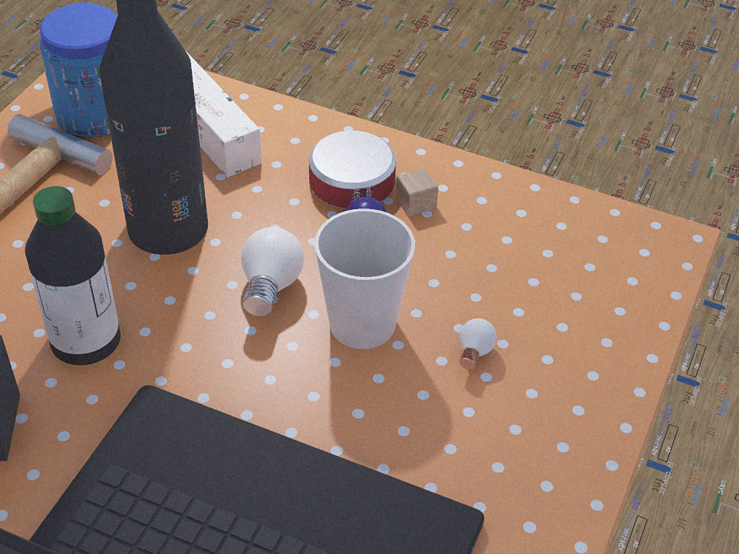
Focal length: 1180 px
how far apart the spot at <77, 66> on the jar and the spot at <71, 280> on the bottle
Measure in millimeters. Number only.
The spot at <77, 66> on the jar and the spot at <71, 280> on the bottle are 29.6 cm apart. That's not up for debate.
296

